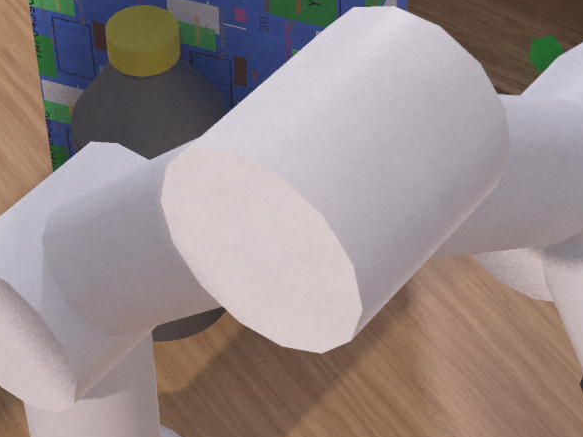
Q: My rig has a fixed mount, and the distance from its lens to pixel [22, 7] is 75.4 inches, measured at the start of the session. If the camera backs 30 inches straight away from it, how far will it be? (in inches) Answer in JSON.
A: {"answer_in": 105.4}
